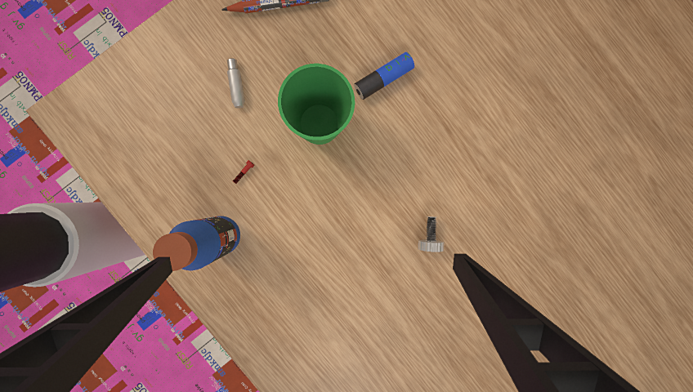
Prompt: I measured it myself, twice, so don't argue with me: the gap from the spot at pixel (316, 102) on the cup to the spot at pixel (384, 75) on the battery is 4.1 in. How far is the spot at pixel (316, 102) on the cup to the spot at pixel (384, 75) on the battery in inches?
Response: 4.1 in

